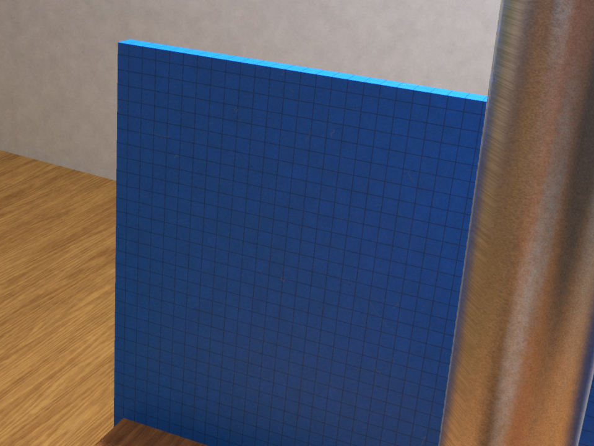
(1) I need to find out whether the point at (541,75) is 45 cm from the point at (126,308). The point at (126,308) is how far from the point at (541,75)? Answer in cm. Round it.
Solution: 54 cm
